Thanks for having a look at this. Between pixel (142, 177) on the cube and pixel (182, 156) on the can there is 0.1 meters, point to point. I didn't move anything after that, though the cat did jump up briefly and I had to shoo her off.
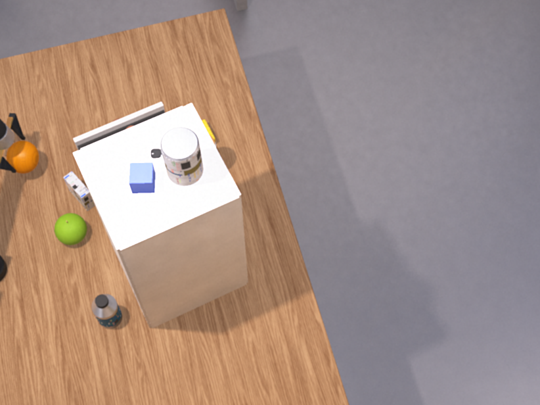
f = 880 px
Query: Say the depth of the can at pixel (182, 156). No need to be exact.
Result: 1.5 meters
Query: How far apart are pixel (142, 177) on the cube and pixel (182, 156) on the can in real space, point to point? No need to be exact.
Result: 0.1 meters
